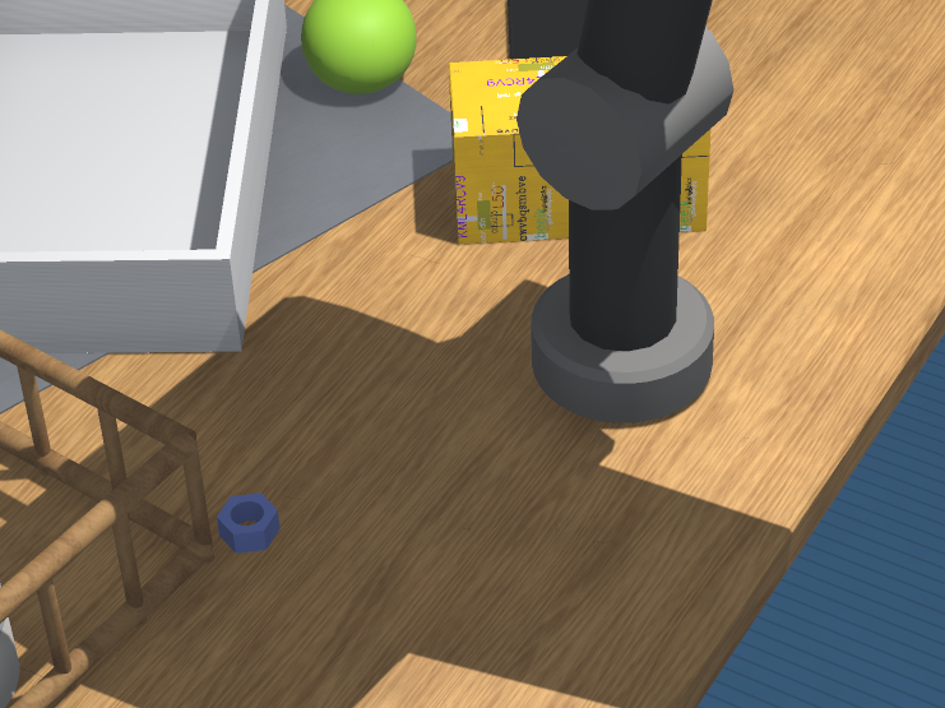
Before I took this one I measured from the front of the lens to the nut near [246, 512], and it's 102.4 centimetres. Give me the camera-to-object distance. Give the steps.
Distance ~ 102.4 cm (your figure)
There's nothing to calculate: the depth is 102.4 cm.
